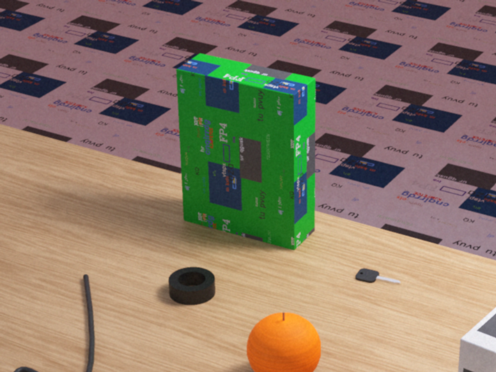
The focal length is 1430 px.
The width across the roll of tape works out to 0.05 metres.
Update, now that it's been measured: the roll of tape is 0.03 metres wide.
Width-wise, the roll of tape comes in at 0.03 metres.
